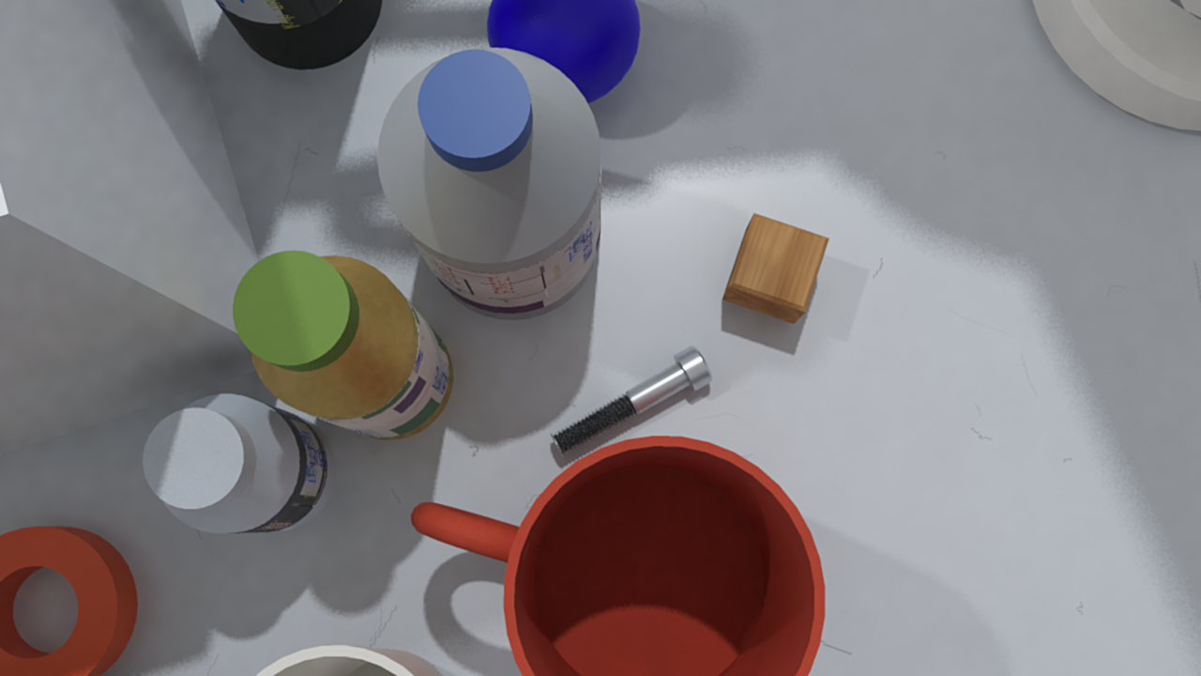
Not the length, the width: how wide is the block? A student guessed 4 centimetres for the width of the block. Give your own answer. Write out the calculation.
Distance from the camera ≈ 43.5 cm
Endpoints: (736, 256), (814, 282)
Apparent size = √((814 - 736)² + (282 - 256)²) = 82 px
Focal length ≈ 1210 px
Physical size = distance from the camera · apparent size / focal length = 43.5 · 82 / 1210 = 2.9 cm
